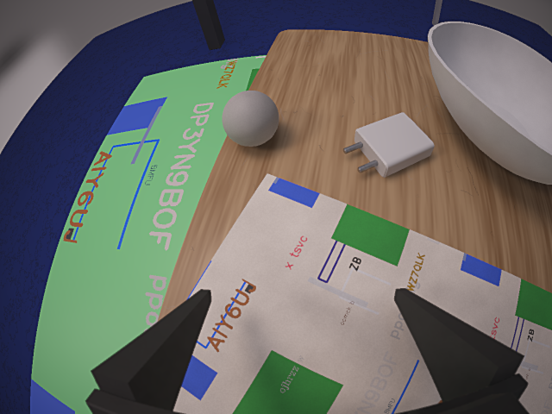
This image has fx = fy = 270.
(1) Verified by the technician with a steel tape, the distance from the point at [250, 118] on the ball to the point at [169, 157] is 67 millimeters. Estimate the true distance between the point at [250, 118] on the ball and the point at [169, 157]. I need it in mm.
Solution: 67
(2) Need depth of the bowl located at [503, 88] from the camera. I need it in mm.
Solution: 142
